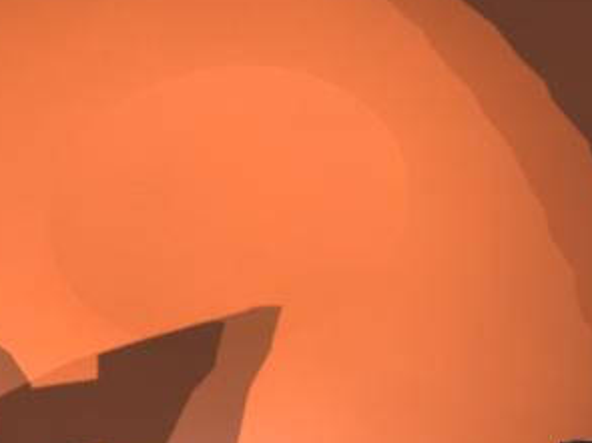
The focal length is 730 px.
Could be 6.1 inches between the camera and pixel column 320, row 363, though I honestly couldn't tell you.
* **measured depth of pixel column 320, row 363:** 6.9 inches
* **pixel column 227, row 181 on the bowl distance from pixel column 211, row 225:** 0.4 inches
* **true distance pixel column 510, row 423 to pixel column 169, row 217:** 3.5 inches
